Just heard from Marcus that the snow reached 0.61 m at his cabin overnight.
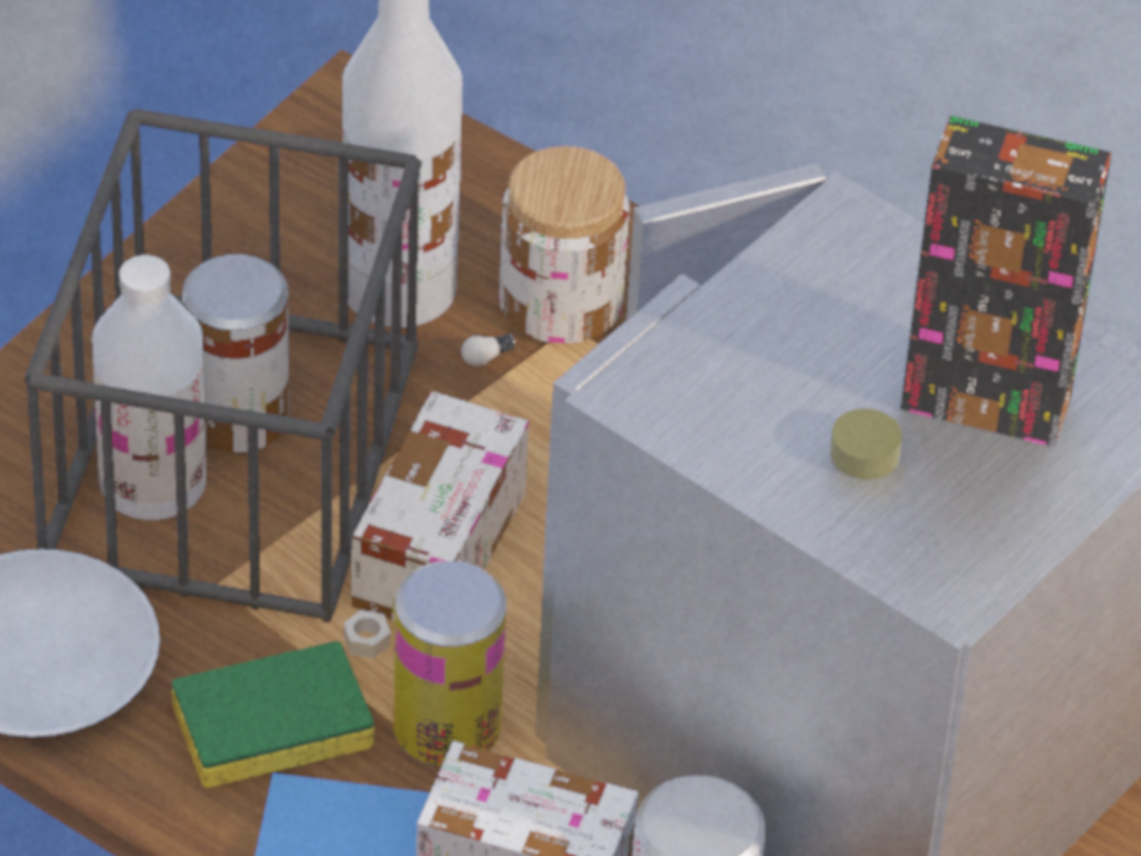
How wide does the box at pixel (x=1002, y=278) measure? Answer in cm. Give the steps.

Depth ≈ 259.9 cm
Opposite edges: (917, 266), (1087, 295)
Size in pixels = √((1087 - 917)² + (295 - 266)²) = 172 px
Focal length ≈ 4830 px
Physical size = depth · size in pixels / focal length = 259.9 · 172 / 4830 = 9.3 cm
